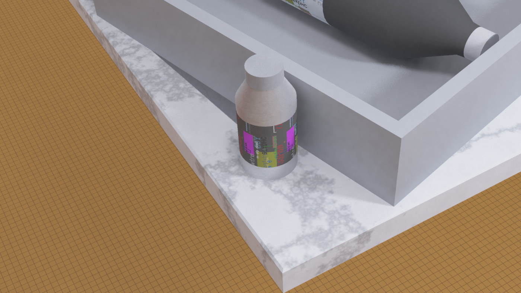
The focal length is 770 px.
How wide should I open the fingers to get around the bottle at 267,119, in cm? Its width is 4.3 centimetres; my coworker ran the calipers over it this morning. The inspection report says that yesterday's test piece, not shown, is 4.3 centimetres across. 4.3 centimetres
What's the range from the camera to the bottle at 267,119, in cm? approximately 54.2 centimetres
